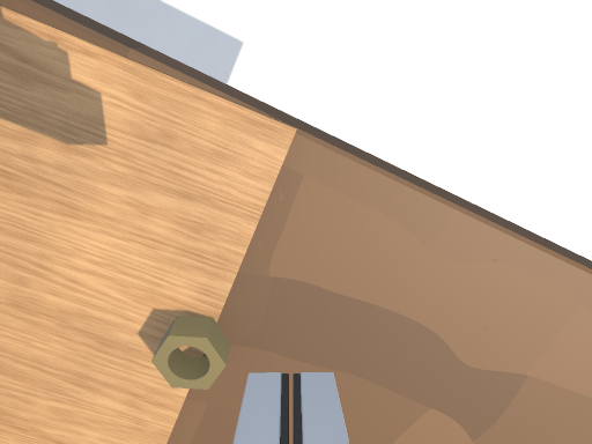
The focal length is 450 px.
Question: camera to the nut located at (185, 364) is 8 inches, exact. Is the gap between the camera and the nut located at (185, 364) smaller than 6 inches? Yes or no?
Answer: No.

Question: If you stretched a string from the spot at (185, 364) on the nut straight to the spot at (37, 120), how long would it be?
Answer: ~5 inches.

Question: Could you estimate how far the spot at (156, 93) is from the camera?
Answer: ~6 inches.

